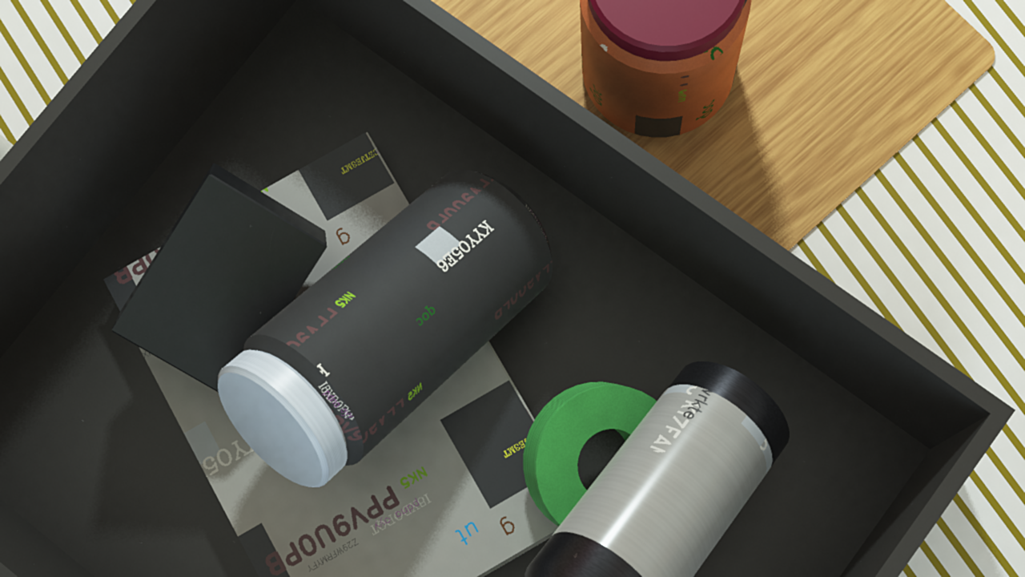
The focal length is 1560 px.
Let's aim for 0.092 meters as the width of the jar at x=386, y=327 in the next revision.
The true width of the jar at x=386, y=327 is 0.069 meters.
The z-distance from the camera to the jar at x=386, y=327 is 0.658 meters.
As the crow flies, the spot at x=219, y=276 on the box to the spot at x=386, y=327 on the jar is 0.087 meters.
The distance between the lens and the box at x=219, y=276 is 0.693 meters.
